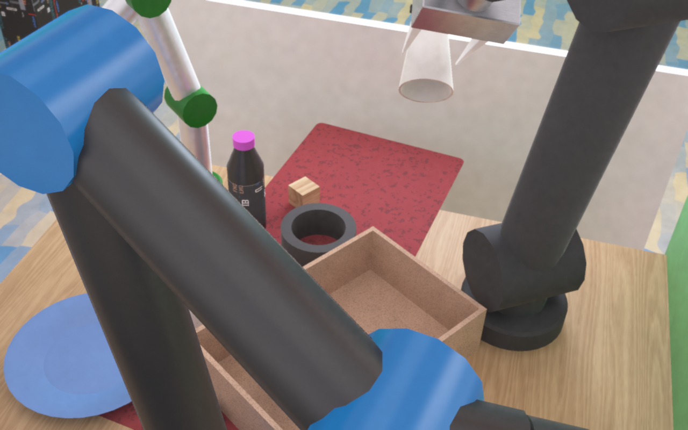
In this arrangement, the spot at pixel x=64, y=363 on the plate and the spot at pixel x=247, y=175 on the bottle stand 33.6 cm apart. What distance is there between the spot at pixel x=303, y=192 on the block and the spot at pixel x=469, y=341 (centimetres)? The segment joining the spot at pixel x=303, y=192 on the block and the spot at pixel x=469, y=341 has a length of 35.7 cm.
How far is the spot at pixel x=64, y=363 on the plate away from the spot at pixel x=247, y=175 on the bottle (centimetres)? Measured in 3D, the distance from the spot at pixel x=64, y=363 on the plate to the spot at pixel x=247, y=175 on the bottle is 33.6 cm.
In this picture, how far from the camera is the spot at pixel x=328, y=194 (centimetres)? The camera sees the spot at pixel x=328, y=194 at a depth of 125.3 cm.
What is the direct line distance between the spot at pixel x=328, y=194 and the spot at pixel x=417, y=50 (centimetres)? A straight line from the spot at pixel x=328, y=194 to the spot at pixel x=417, y=50 would be 26.5 cm long.
